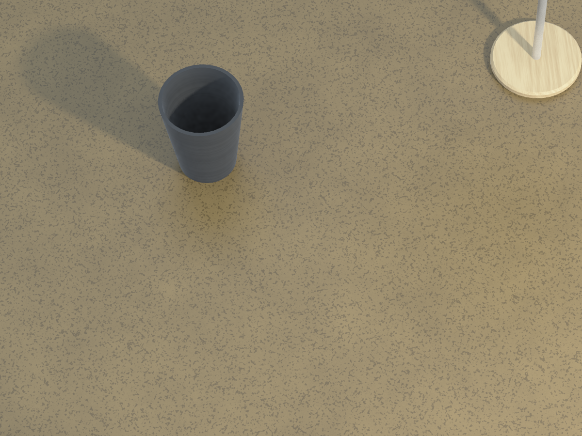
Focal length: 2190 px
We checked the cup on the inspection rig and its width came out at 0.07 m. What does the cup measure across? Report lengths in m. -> 0.07
